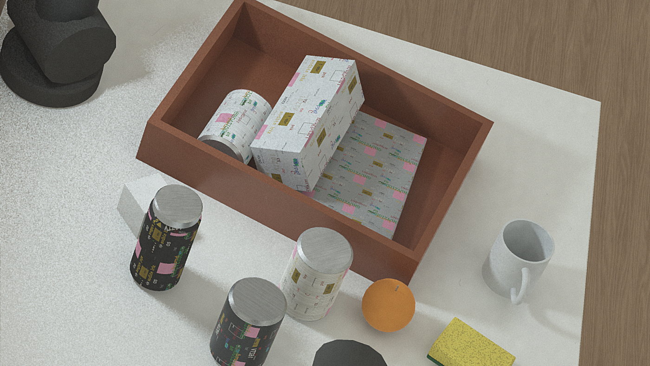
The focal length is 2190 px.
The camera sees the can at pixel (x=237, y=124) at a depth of 9.5 ft.
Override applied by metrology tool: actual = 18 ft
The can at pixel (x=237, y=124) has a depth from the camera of 18 ft.
